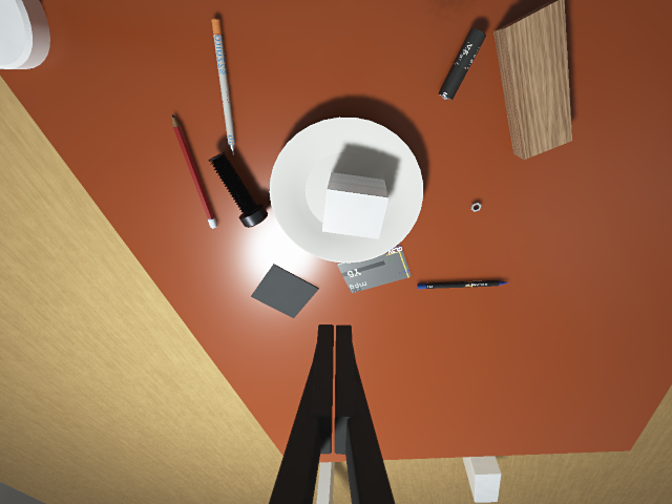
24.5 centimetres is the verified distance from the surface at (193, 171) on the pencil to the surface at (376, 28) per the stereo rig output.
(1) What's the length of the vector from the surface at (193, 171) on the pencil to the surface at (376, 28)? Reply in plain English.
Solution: Between the surface at (193, 171) on the pencil and the surface at (376, 28), the distance is 24.5 centimetres.
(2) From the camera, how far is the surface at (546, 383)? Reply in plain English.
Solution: The distance from the camera to the surface at (546, 383) is 52.7 centimetres.
